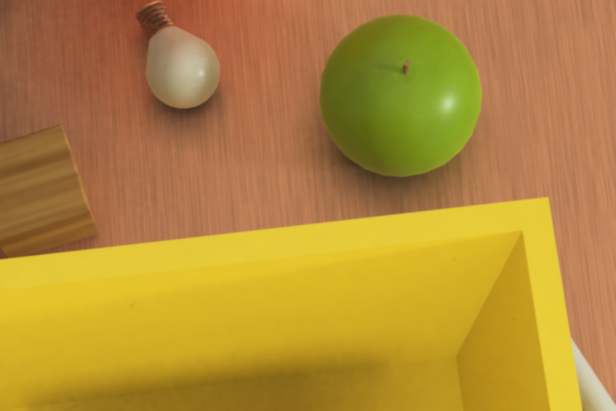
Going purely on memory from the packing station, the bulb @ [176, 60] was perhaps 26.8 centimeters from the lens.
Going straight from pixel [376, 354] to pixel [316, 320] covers 9 centimeters.
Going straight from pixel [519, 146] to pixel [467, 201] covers 3.4 centimeters.
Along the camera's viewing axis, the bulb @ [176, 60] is 77.7 centimeters out.
